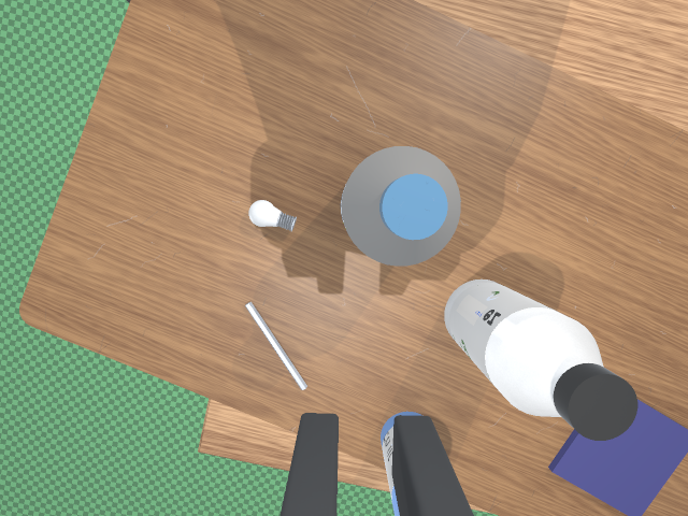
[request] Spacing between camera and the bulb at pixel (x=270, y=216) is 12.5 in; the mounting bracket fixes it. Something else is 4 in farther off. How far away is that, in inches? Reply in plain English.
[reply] That comes to 16.5 in.
